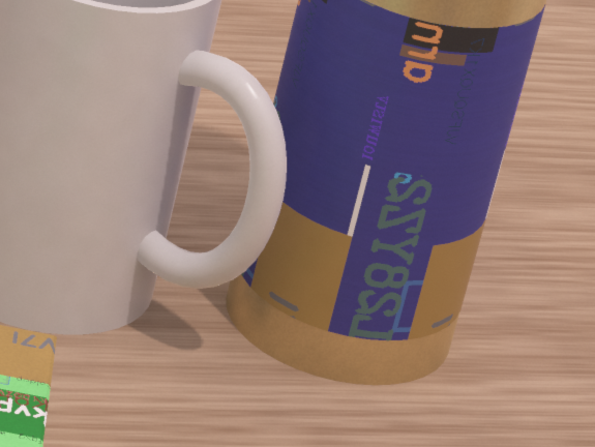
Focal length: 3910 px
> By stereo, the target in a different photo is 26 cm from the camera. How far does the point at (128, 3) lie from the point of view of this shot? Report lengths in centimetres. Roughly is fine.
110 cm, roughly.
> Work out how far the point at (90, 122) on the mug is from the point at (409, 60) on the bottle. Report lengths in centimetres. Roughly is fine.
The distance is about 9 cm.
